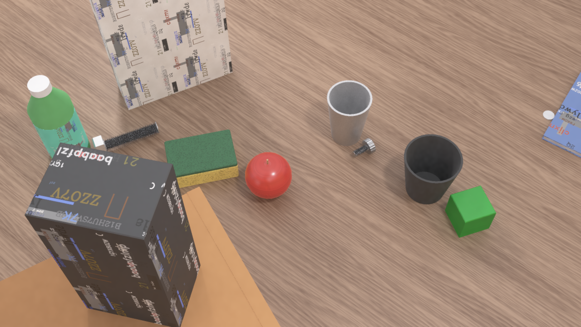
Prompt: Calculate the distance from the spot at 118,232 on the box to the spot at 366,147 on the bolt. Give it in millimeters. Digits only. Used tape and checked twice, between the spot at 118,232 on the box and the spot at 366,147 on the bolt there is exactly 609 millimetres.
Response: 609

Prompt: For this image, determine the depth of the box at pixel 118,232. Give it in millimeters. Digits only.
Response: 439

